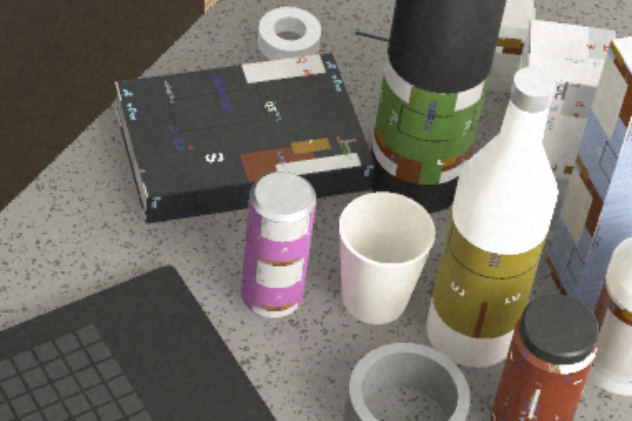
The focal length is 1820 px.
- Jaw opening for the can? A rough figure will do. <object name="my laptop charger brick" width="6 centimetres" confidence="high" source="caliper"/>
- 5 centimetres
